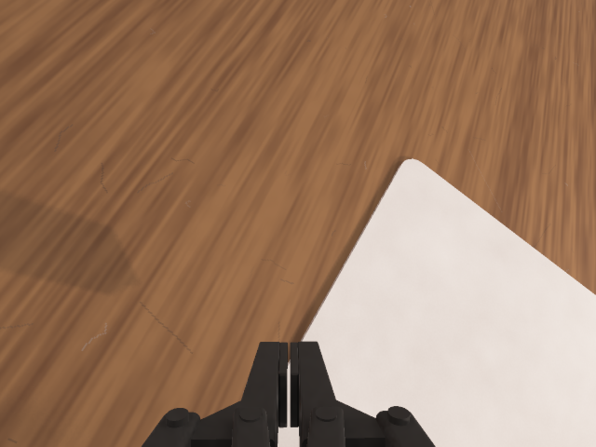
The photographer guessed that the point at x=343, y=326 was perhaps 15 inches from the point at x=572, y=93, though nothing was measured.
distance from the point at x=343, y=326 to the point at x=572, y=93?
around 12 inches

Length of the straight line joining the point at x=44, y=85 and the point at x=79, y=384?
around 5.2 inches

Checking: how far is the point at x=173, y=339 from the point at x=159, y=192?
around 2.6 inches

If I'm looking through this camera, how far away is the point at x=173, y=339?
around 6.2 inches

